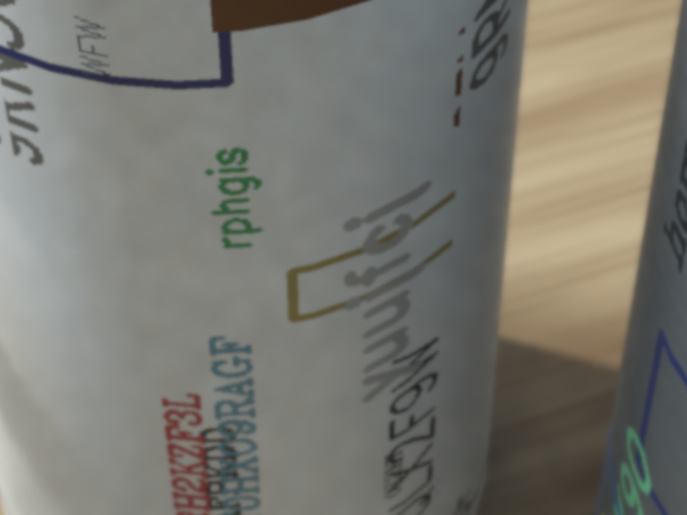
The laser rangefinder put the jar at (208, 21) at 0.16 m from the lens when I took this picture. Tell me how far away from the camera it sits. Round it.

It's 0.16 m away.

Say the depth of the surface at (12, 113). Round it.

0.17 m from the camera.

